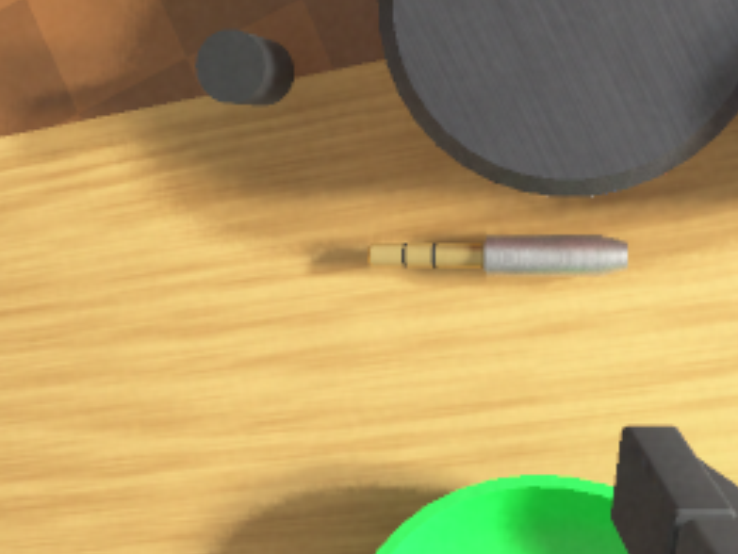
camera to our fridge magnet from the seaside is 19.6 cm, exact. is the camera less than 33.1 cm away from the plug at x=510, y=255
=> yep
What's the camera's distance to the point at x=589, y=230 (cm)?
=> around 26.2 cm
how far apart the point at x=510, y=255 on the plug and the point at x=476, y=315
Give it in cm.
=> around 2.2 cm
